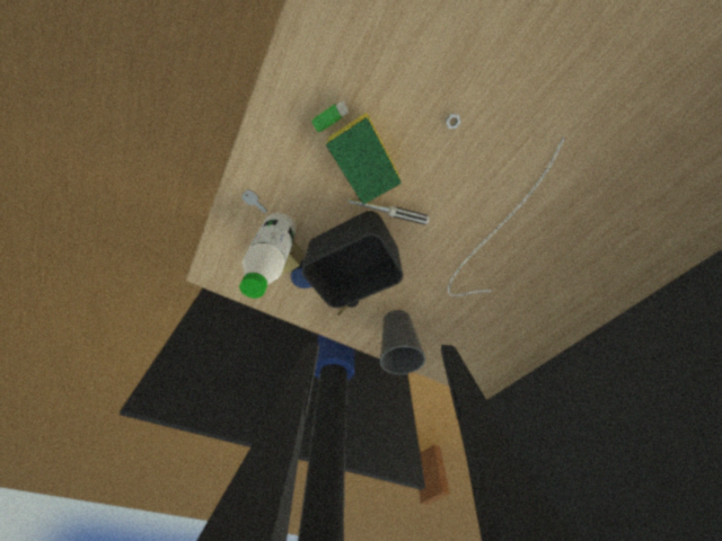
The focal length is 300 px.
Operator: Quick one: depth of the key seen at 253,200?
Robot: 0.443 m.
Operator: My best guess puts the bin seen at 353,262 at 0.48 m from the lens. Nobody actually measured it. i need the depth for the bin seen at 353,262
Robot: 0.509 m.
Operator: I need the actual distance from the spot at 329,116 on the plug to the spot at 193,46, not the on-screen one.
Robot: 0.855 m.
